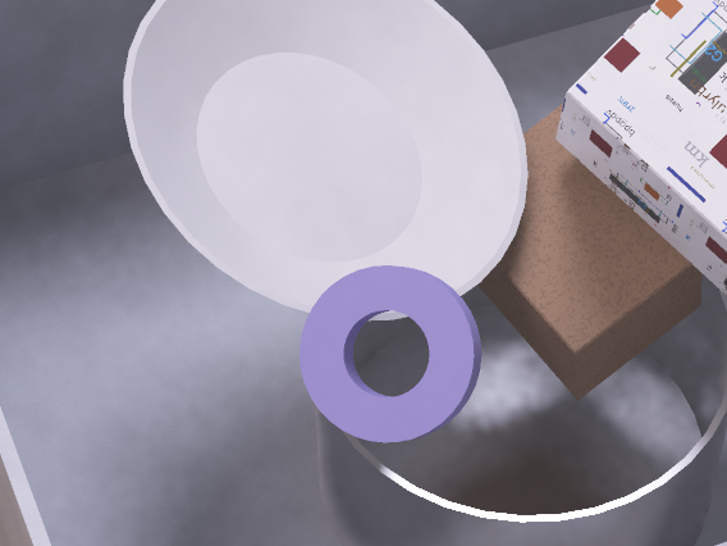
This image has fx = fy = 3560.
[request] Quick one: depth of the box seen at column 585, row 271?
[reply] 139 centimeters
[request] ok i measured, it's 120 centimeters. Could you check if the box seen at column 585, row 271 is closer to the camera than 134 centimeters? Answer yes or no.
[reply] yes
